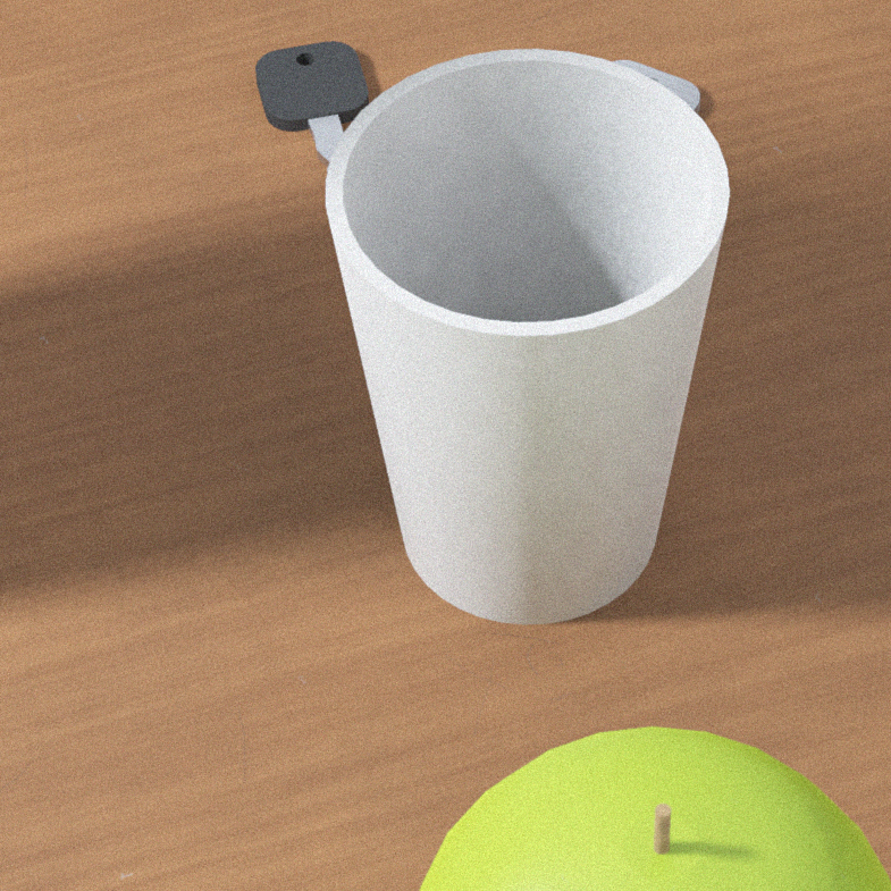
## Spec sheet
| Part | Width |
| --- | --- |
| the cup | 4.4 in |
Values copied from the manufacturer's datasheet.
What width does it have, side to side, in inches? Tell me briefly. 4.4 in
